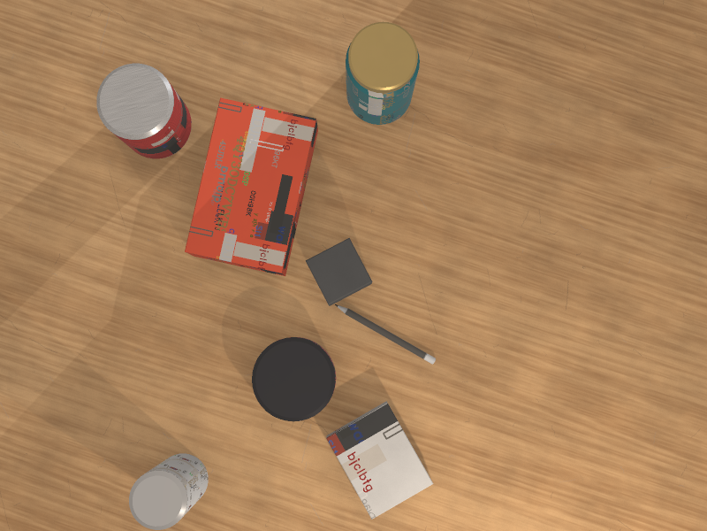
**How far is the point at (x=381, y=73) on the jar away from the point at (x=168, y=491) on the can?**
16.8 inches.

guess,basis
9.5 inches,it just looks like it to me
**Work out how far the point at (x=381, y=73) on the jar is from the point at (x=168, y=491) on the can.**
16.8 inches.

